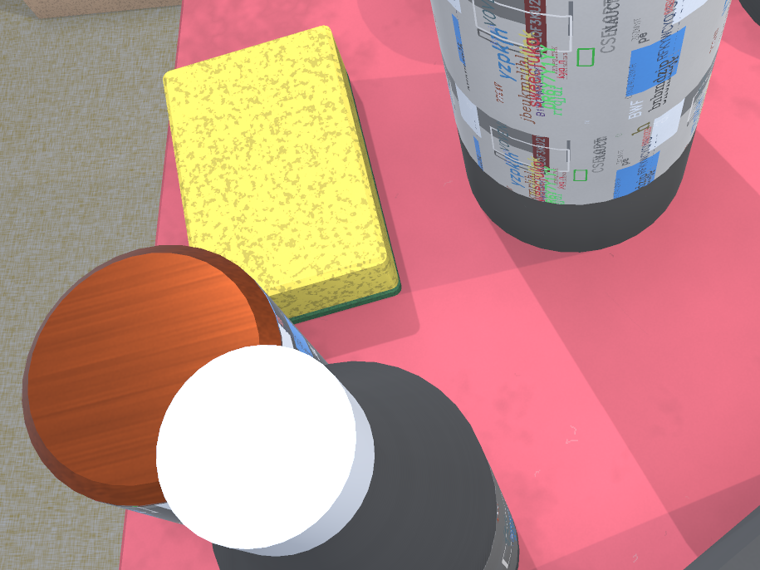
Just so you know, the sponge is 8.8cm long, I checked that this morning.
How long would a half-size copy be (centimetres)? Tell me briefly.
That comes to 4.4cm.
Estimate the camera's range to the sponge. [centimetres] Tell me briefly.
The sponge has a depth from the camera of 25.3cm.
